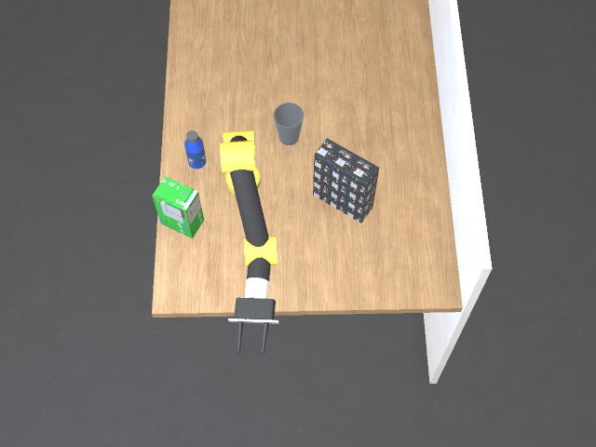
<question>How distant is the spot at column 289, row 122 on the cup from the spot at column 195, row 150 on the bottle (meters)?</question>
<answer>0.28 m.</answer>
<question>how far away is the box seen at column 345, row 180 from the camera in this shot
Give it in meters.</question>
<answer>2.13 m.</answer>
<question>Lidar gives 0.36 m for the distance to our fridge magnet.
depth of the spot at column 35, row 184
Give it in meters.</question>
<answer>3.02 m.</answer>
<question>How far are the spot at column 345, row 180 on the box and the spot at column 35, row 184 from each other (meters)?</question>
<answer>1.36 m.</answer>
